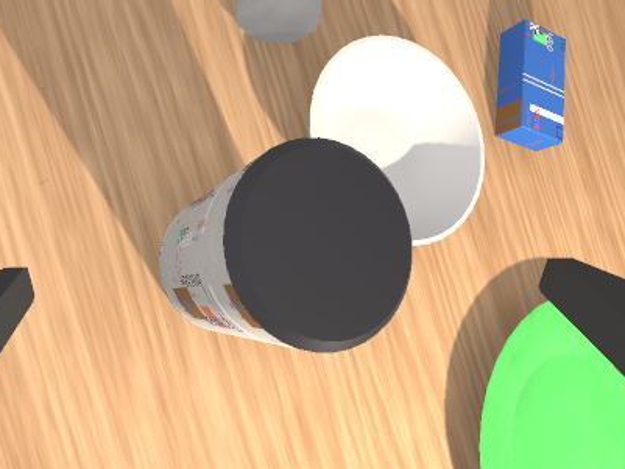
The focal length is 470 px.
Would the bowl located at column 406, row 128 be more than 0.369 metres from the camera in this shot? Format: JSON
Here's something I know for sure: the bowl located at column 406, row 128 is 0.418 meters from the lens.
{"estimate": true}
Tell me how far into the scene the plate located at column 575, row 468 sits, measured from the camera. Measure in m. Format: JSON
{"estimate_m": 0.467}
